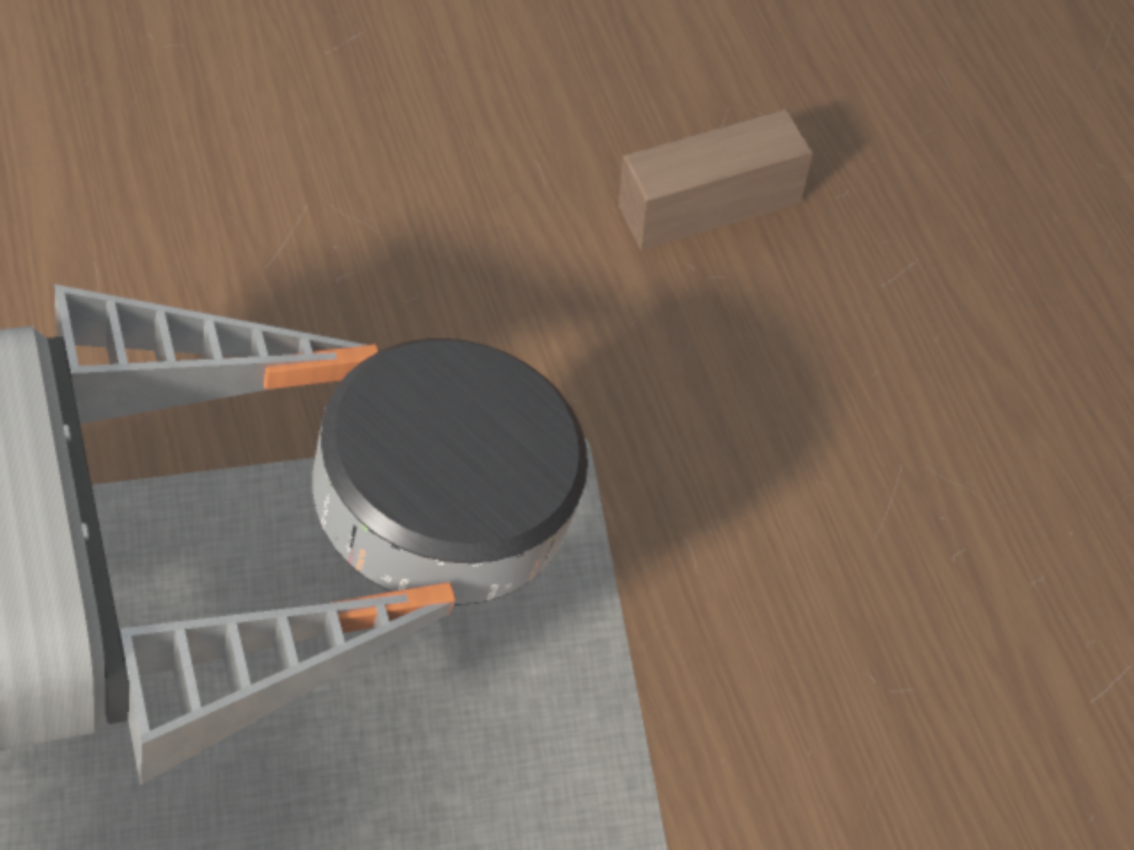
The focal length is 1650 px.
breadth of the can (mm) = 83
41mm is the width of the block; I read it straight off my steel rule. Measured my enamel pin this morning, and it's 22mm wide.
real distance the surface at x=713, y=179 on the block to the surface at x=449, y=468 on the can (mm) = 229
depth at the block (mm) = 676
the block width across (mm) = 41
